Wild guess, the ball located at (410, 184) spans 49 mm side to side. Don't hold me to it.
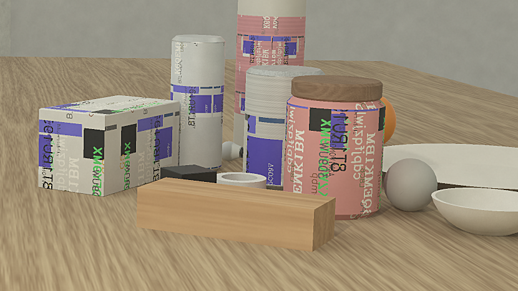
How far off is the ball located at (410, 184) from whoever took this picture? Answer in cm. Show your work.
Actual size ~ 4.4 cm
Opposite edges: (384, 184), (437, 184)
Size in pixels = 437 - 384 = 53 px
Focal length ~ 1140 px
Depth = focal length * actual size / size in pixels = 1140 * 4.4 / 53 = 94.6 cm
